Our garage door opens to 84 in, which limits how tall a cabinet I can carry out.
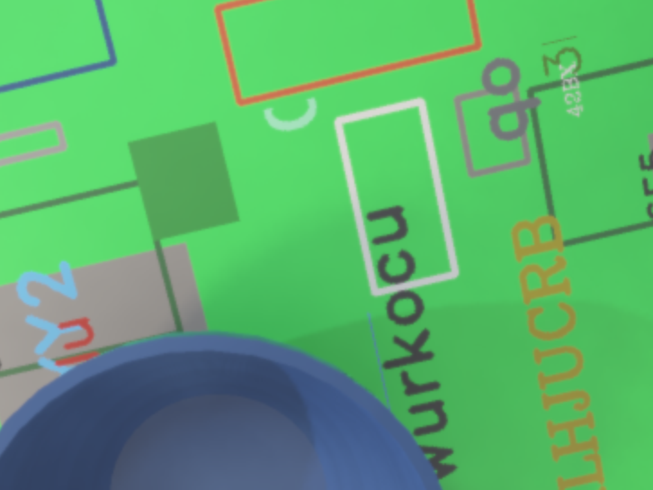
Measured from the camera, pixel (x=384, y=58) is 6.7 in away.
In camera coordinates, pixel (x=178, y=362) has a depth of 6.3 in.
